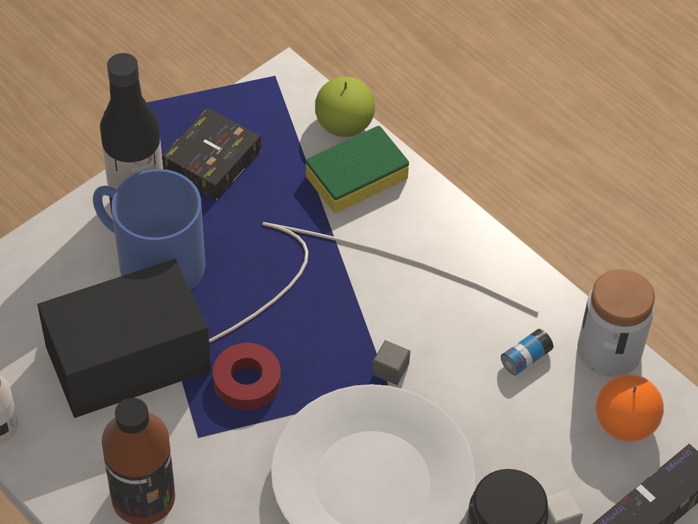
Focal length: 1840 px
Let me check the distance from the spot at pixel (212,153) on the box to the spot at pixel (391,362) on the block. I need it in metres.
0.33
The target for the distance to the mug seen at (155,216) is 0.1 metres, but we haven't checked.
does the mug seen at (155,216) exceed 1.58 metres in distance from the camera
Yes
